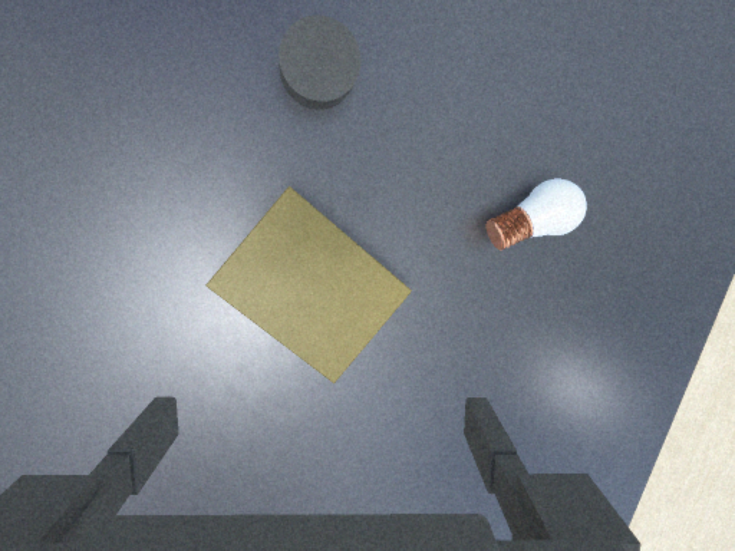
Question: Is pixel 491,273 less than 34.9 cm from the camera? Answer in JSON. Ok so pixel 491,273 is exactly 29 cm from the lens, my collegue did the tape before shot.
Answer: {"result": true}

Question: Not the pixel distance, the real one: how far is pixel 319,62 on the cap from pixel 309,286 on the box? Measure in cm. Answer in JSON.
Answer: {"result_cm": 11.3}

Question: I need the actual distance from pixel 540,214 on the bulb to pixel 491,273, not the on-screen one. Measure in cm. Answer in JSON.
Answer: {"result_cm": 4.7}

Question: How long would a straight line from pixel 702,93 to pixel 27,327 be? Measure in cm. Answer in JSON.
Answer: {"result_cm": 41.1}

